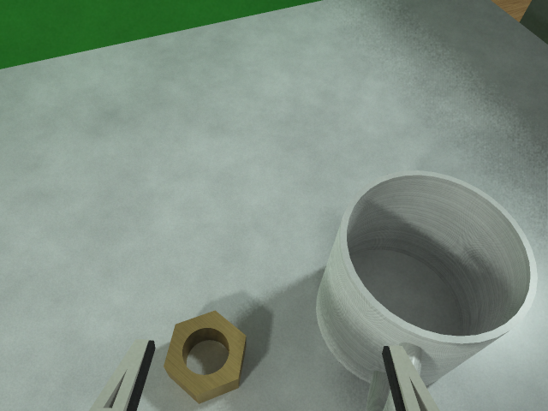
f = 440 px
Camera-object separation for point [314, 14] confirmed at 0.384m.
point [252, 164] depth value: 0.282m
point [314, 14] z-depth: 0.384m
